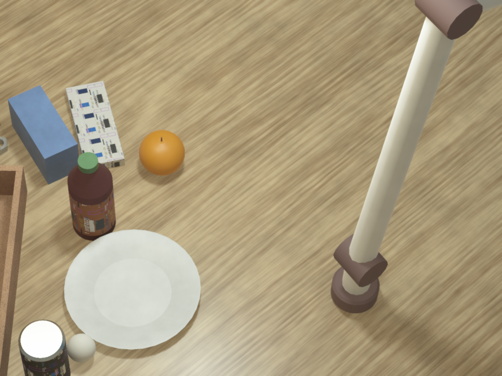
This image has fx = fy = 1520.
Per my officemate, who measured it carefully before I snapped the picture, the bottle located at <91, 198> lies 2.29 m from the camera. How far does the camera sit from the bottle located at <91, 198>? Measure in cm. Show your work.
Depth = 229.0 cm (your figure)
Answer: 229.0 cm
